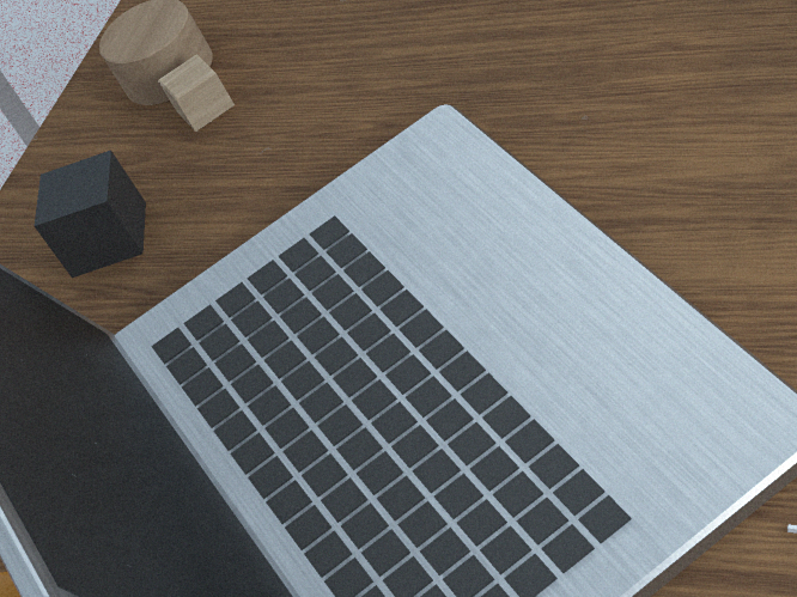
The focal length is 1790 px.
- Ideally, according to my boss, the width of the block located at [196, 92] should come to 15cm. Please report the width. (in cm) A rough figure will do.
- about 3cm
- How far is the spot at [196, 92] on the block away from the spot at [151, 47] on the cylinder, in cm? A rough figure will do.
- about 5cm
